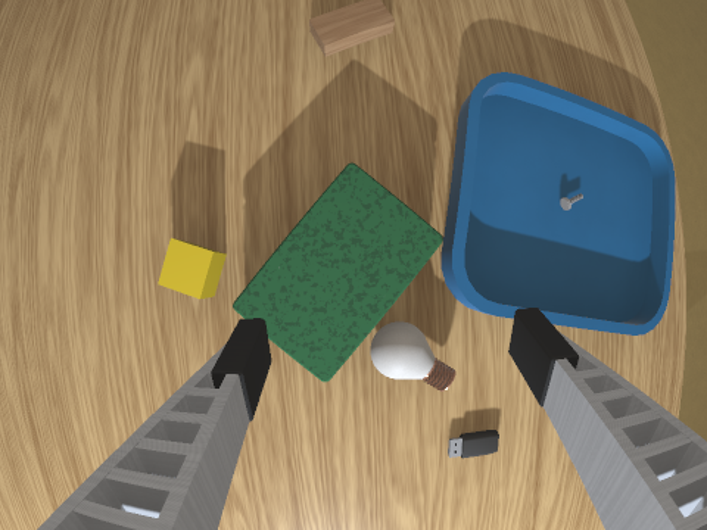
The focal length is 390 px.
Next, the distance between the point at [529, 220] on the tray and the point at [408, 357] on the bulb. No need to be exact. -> 13cm
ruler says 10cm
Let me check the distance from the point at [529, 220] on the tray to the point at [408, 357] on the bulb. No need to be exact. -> 10cm
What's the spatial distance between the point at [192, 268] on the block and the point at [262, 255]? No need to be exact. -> 4cm
